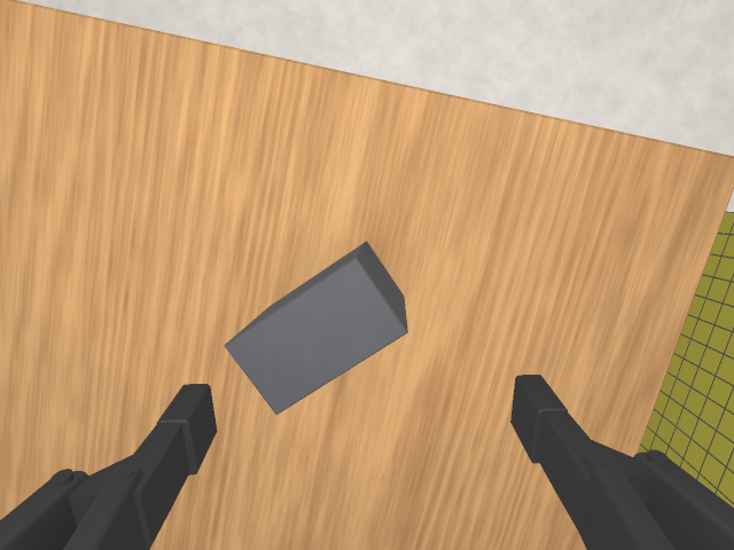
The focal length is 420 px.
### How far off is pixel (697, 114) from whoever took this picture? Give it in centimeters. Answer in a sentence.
The depth of pixel (697, 114) is 105 cm.

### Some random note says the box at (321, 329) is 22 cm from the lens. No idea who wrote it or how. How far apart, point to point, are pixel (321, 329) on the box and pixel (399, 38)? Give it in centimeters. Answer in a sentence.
Between pixel (321, 329) on the box and pixel (399, 38), the distance is 105 cm.

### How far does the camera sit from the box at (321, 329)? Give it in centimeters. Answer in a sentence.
The depth of the box at (321, 329) is 23 cm.

